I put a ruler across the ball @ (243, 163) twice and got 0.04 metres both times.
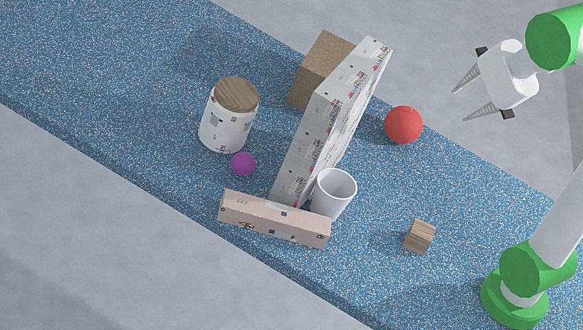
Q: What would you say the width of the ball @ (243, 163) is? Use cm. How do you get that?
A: True span = 4.0 cm (given)
No estimate is needed, so the answer is 4.0 cm.
